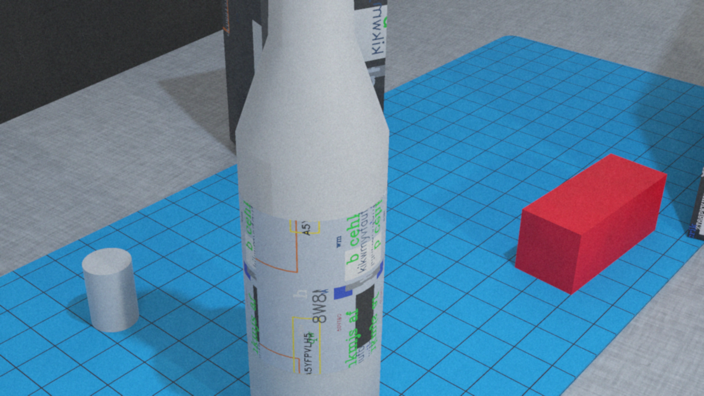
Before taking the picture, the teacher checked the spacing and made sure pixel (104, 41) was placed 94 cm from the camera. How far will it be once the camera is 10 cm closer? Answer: 84 cm
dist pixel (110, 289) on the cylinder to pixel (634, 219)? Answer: 29.4 cm
